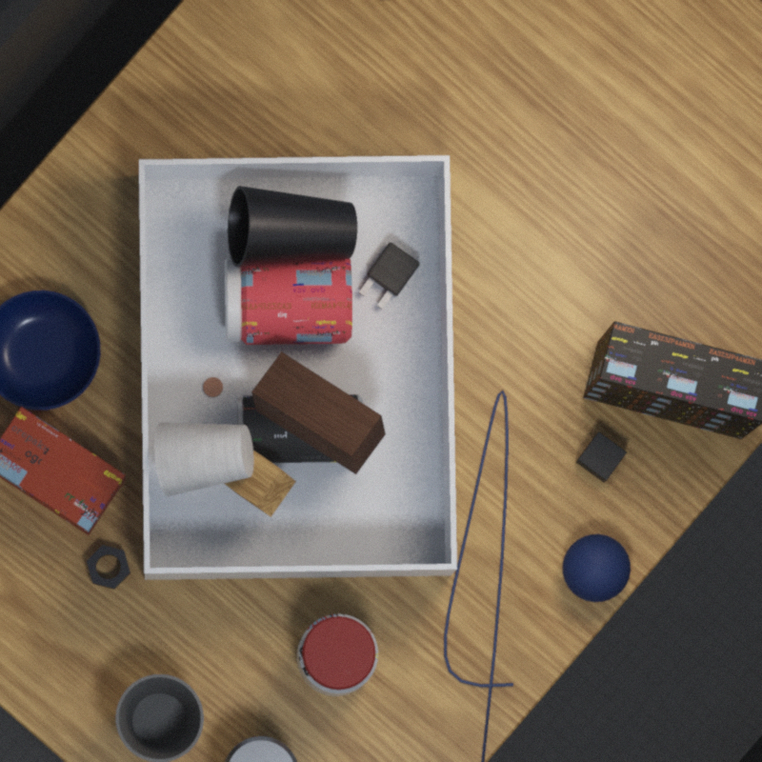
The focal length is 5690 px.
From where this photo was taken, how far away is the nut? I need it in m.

5.6

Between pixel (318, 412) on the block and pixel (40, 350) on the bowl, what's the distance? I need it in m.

0.3

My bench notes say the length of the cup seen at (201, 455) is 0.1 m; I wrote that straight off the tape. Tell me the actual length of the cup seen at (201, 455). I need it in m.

0.1

